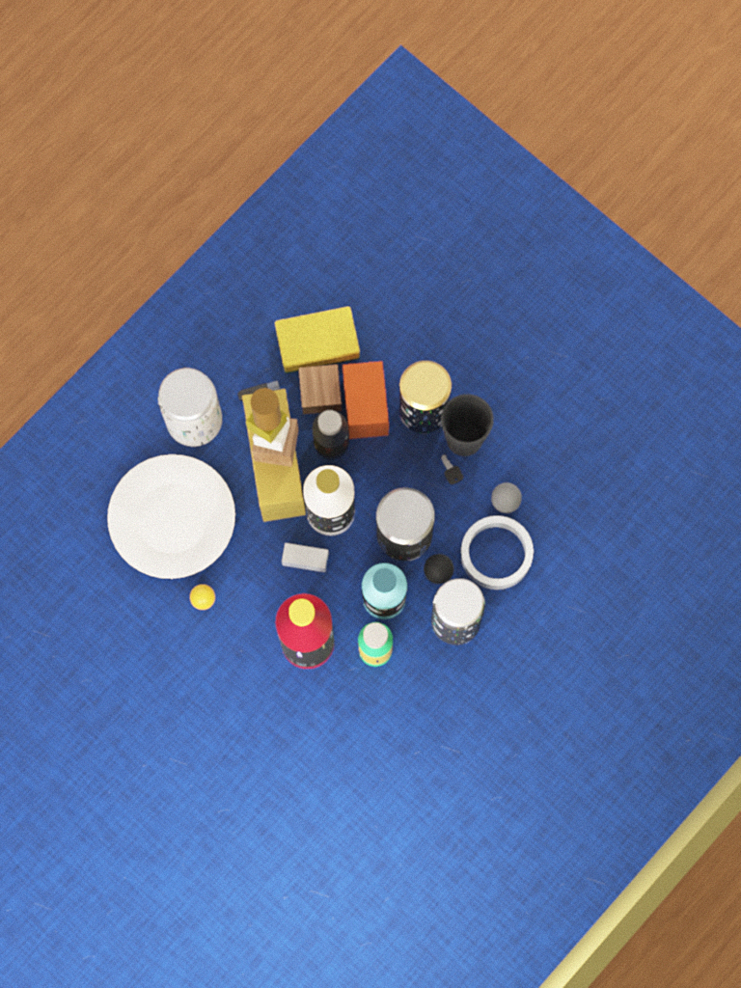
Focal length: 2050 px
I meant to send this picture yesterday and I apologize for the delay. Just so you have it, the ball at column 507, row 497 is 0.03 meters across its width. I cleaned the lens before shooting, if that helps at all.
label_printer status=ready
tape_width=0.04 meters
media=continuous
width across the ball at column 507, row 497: 0.03 meters
